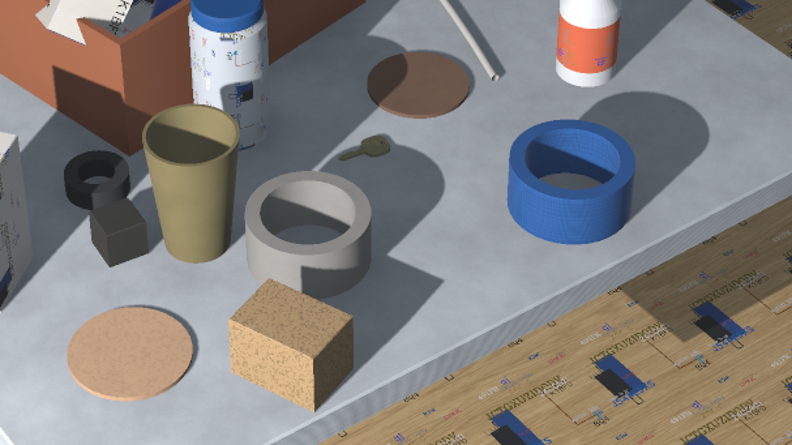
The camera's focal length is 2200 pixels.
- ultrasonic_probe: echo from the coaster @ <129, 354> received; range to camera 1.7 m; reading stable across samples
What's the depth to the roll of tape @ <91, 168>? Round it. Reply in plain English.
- That's 1.9 m.
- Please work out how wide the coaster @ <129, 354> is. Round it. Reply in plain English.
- 0.1 m
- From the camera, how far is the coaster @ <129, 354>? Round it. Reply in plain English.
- According to the information above, 1.7 m.
